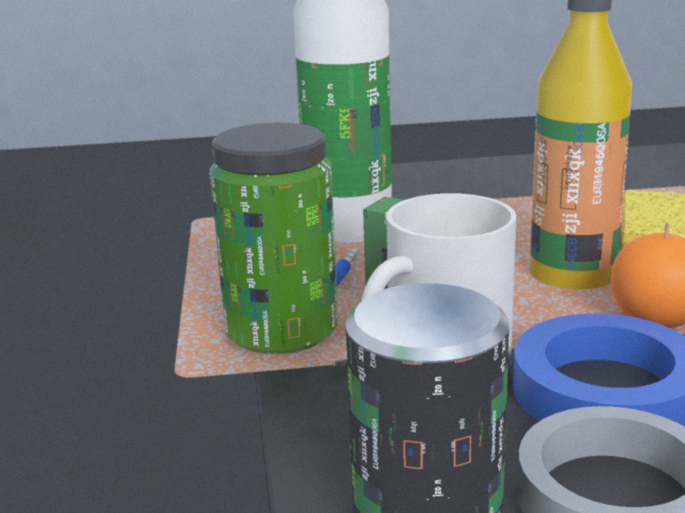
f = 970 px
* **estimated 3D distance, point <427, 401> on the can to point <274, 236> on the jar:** 214 millimetres
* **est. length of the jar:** 150 millimetres
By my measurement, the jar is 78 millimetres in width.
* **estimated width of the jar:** 78 millimetres
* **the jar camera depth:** 622 millimetres
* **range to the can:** 432 millimetres
